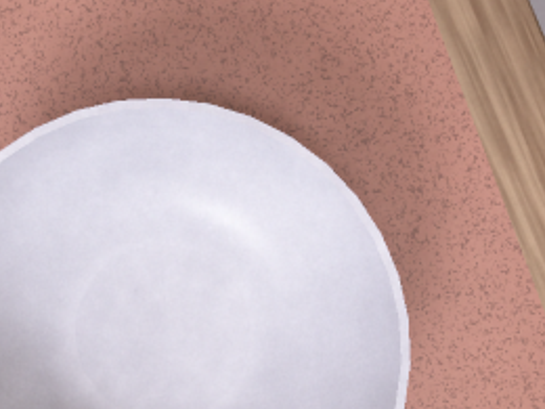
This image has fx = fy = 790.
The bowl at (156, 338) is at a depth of 303 millimeters.
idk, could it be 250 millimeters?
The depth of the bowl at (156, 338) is 303 millimeters.
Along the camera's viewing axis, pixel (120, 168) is 289 millimeters out.
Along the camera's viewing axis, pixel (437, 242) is 316 millimeters out.
